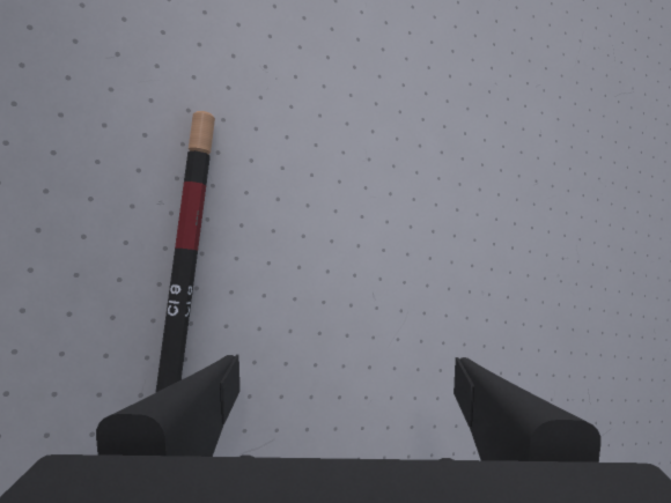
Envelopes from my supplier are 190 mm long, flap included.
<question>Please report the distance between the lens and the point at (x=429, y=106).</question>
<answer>197 mm, roughly.</answer>
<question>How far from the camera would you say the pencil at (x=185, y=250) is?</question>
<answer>It's about 146 mm away.</answer>
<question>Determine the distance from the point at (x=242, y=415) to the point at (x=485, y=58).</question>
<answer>Just about 189 mm.</answer>
